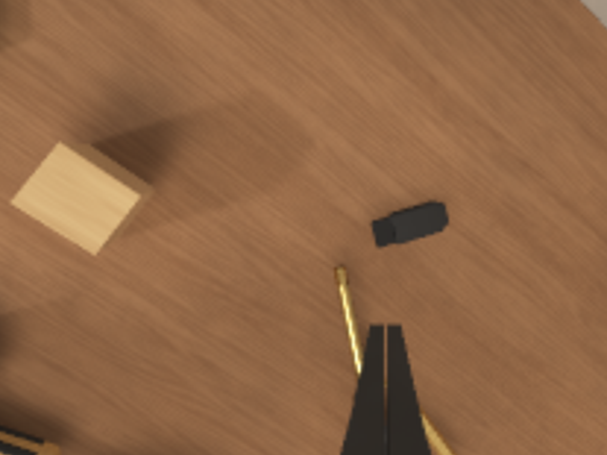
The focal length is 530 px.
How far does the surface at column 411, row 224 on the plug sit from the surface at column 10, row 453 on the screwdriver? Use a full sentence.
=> The Euclidean distance from the surface at column 10, row 453 on the screwdriver to the surface at column 411, row 224 on the plug measures 23.4 centimeters.
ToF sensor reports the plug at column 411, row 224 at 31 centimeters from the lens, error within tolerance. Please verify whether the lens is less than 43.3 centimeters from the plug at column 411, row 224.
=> Yep.
